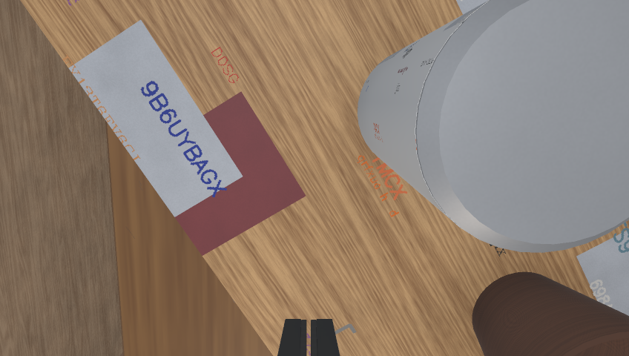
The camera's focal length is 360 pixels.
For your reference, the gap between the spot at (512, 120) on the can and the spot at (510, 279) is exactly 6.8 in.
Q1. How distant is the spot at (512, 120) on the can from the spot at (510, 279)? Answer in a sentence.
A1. The stated value is 6.8 in.

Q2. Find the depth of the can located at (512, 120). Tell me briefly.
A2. Depth: 3.3 in.

